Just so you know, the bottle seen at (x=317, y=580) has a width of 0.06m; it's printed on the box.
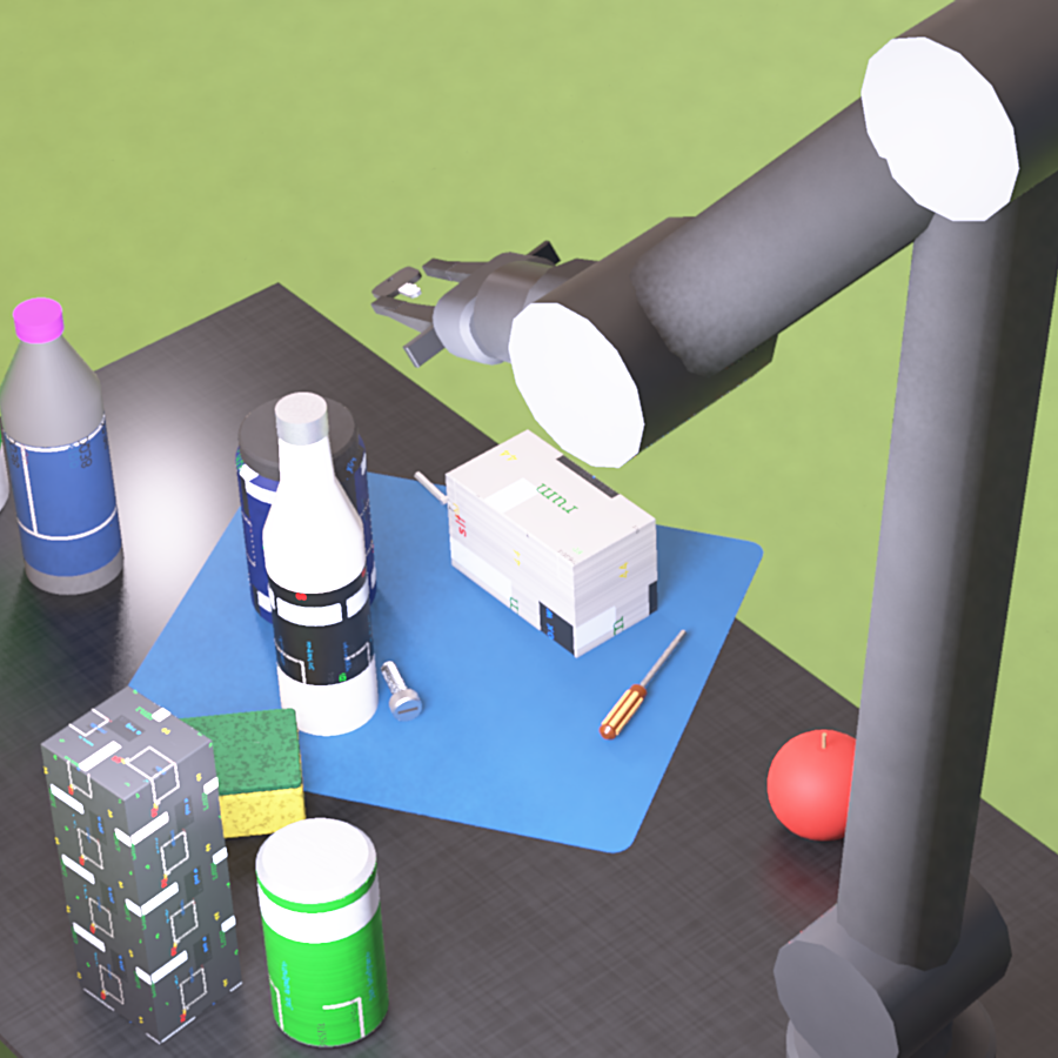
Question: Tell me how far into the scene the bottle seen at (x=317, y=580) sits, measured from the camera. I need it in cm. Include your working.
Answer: Physical size ≈ 6.0 cm, as given
Endpoints: (267, 568), (364, 559)
Size in the image = √((364 − 267)² + (568 − 559)²) = 97 px
Focal length ≈ 3940 px
Distance = focal length × physical size / size in the image = 3940 × 6.0 / 97 = 243.7 cm
